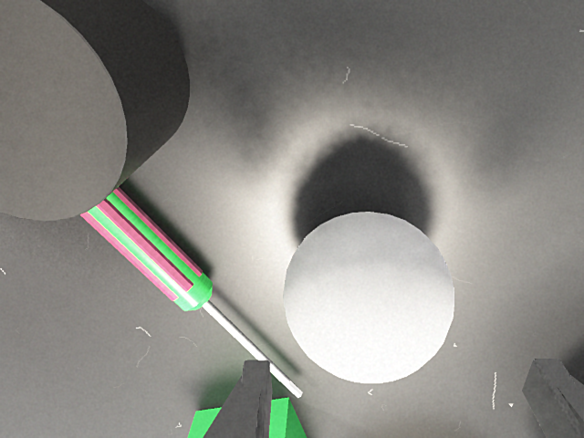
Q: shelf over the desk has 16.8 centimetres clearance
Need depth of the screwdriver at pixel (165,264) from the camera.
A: 16 centimetres
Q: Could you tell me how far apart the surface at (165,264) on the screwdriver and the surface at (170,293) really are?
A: 1.3 centimetres
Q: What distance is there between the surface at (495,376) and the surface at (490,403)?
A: 1.9 centimetres
